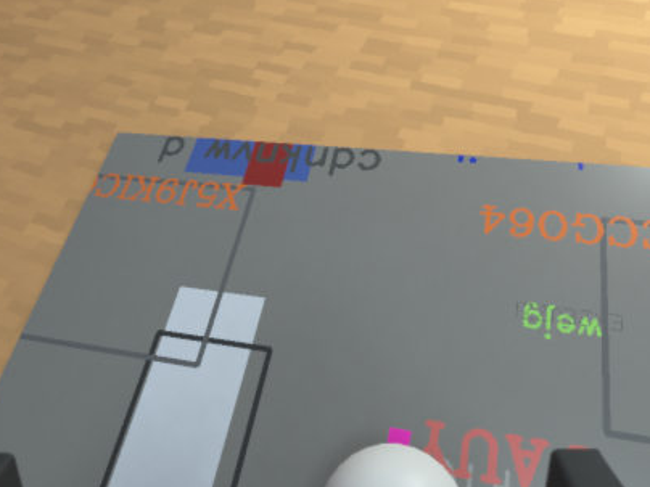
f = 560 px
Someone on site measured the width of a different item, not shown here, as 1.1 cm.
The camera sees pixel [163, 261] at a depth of 37.6 cm.
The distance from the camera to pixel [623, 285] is 30.9 cm.
